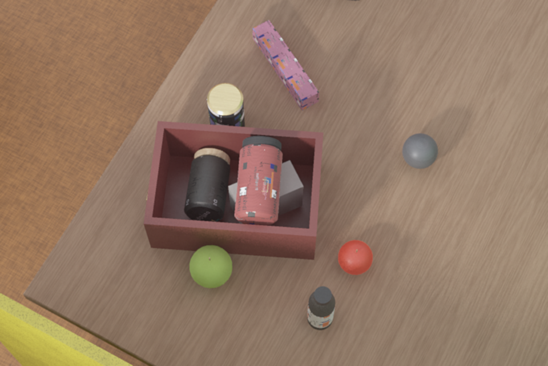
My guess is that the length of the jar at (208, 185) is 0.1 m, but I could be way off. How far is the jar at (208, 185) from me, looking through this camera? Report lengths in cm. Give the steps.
Actual span ≈ 13.5 cm
Edge pixels: (202, 220), (213, 148)
Apparent span = √((213 − 202)² + (220 − 148)²) = 73 px
Focal length ≈ 1070 px
Distance from the camera = focal length × actual span ÷ apparent span = 1070 × 13.5 ÷ 73 = 197.9 cm
